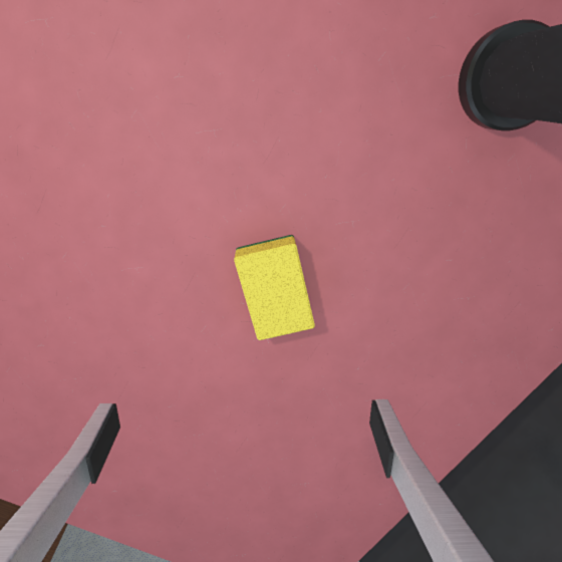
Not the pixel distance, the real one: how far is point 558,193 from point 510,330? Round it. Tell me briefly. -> 16 centimeters
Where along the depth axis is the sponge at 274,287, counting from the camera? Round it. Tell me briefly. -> About 43 centimeters from the camera.
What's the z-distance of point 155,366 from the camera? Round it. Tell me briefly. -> Around 50 centimeters.
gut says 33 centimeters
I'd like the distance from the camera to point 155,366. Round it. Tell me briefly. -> The depth is 50 centimeters.
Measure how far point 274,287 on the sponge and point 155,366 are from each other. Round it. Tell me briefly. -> It's about 18 centimeters.
